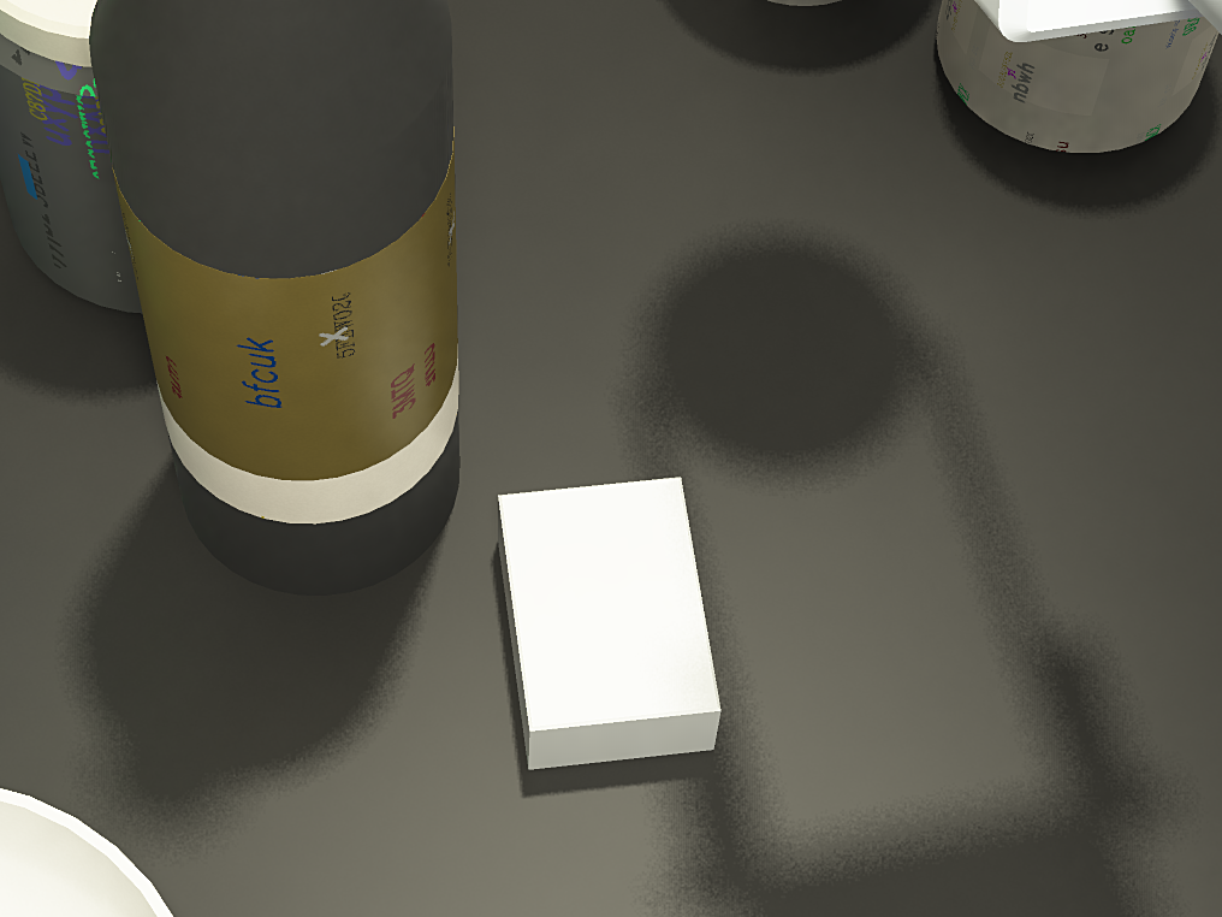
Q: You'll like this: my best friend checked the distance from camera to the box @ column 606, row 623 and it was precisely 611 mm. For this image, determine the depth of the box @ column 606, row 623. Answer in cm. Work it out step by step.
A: Distance from the camera = 61.1 cm (from the question)
No estimate is needed, so the answer is 61.1 cm.
